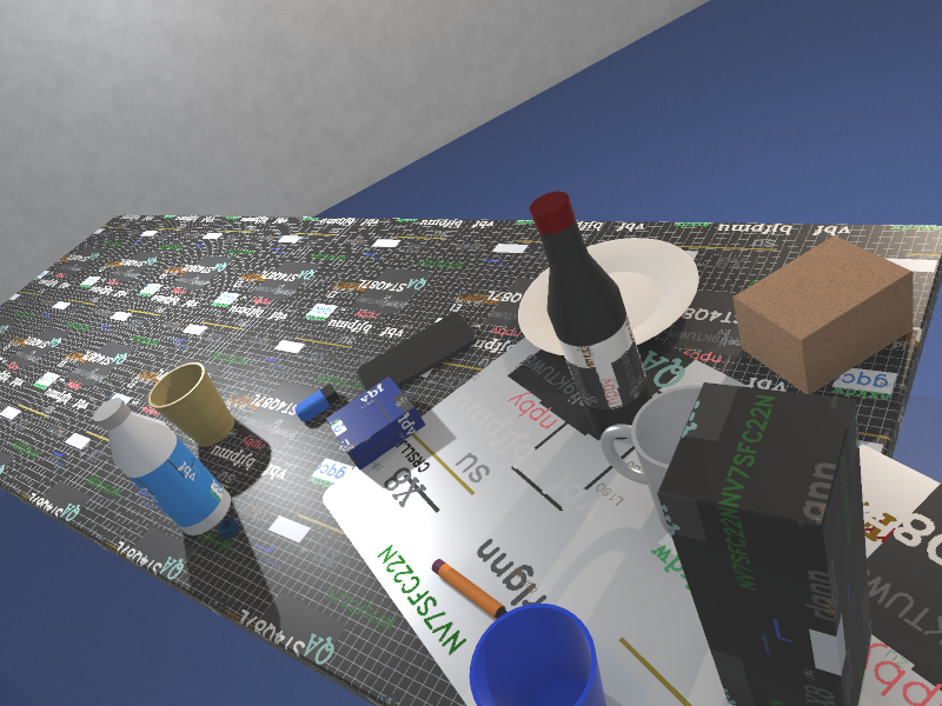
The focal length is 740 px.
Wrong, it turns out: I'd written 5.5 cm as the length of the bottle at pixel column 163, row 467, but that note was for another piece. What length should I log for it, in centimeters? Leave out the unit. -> 16.8
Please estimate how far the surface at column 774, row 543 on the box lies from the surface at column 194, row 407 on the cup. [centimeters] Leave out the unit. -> 68.5
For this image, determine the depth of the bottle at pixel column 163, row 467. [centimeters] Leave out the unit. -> 71.9
